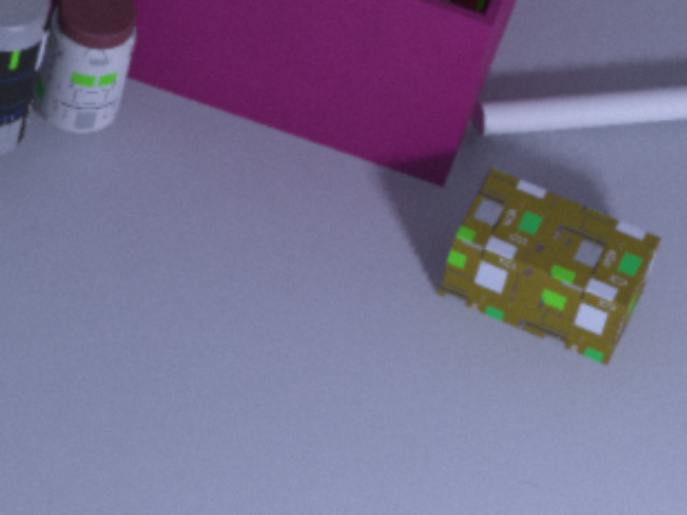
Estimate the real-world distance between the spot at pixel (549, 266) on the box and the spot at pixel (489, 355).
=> Close to 0.08 meters.
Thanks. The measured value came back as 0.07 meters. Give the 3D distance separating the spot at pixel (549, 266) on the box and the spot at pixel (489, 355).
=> The stated value is 0.07 meters.
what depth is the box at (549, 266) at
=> The camera is 4.17 meters from the box at (549, 266).
